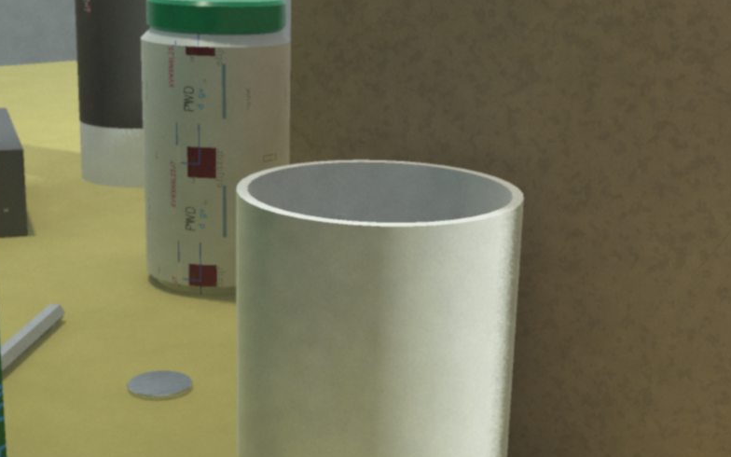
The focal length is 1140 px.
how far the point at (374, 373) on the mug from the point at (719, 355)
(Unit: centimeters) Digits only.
11

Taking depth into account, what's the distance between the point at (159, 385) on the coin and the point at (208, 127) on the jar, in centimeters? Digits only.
13.9

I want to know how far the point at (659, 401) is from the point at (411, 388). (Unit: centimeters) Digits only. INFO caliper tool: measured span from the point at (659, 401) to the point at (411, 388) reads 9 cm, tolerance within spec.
9

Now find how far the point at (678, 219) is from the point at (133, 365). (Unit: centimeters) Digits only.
22.9

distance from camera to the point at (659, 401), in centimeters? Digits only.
33.3

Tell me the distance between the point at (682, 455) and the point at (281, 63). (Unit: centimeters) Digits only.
27

